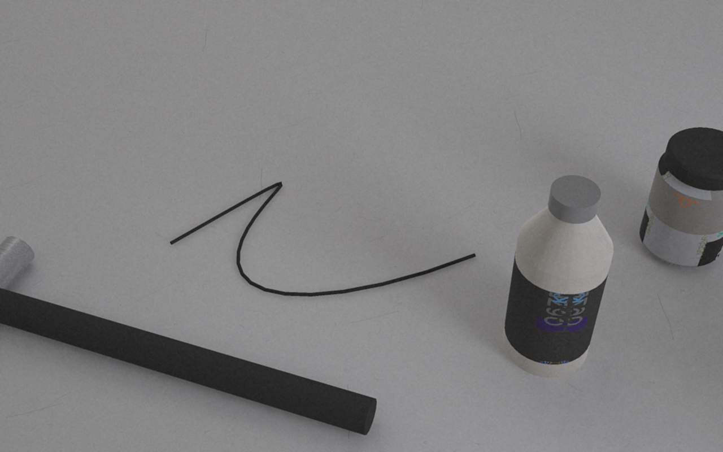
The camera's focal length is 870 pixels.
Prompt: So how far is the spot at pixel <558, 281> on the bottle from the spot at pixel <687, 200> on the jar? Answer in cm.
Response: ~15.5 centimeters

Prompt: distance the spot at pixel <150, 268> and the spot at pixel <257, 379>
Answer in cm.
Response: ~16.3 centimeters

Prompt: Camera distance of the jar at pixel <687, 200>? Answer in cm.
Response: ~63.1 centimeters

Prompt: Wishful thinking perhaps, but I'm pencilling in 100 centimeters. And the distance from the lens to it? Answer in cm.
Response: ~63.1 centimeters

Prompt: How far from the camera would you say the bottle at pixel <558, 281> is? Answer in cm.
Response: ~54 centimeters

